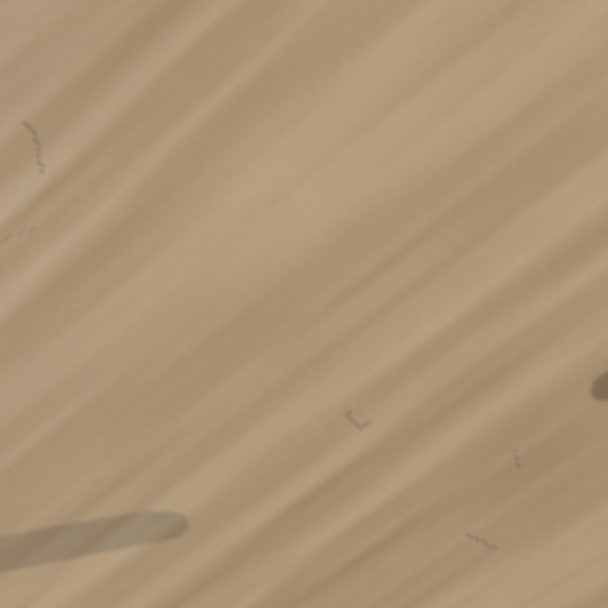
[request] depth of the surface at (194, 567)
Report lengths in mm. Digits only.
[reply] 171
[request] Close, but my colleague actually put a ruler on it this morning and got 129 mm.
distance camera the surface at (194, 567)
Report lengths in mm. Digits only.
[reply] 129
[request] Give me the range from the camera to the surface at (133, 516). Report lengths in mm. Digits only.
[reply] 127
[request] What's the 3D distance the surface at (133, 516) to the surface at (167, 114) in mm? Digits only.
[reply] 48
